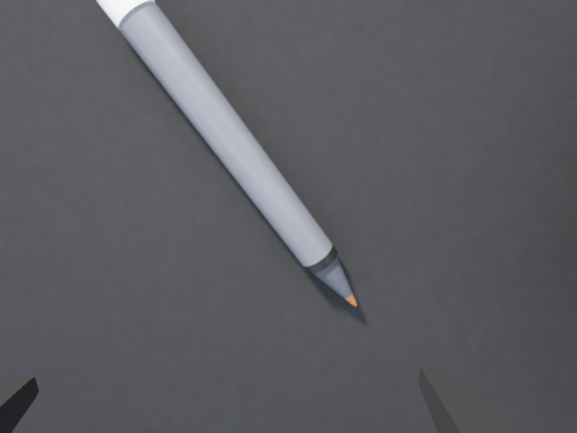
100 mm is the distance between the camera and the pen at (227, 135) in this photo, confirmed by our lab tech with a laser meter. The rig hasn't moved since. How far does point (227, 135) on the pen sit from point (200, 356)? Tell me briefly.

90 mm

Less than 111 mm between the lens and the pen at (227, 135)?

yes

